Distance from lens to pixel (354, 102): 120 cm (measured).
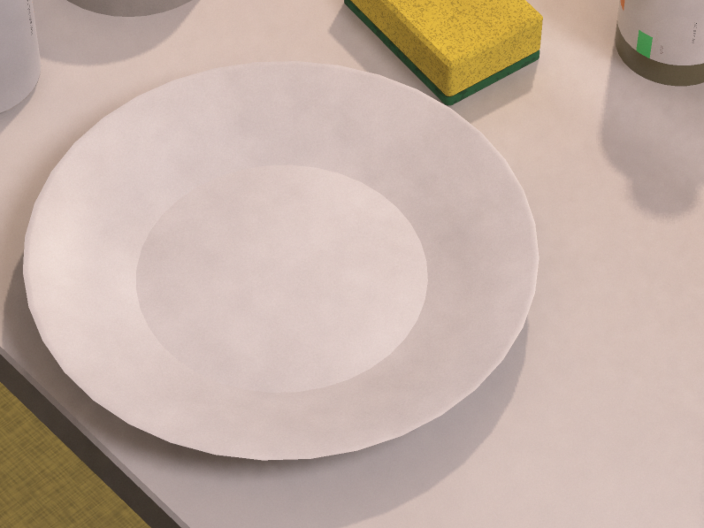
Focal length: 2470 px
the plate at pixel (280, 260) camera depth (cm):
115.5
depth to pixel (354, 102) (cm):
120
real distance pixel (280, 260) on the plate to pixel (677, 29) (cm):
22.7
